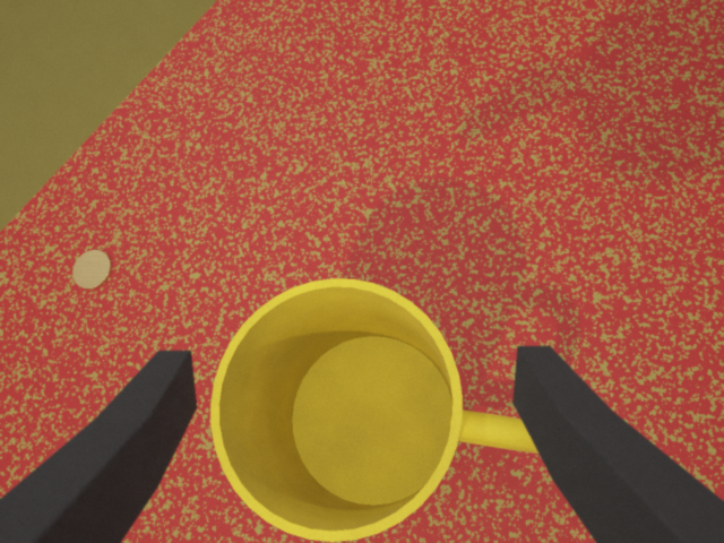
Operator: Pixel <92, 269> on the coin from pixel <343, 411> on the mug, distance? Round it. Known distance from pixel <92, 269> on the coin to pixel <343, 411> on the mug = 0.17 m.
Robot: 0.17 m
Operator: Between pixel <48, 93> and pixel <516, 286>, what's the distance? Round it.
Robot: 1.32 m
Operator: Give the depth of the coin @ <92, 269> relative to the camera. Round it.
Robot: 0.33 m
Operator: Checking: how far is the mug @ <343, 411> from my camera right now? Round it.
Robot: 0.28 m
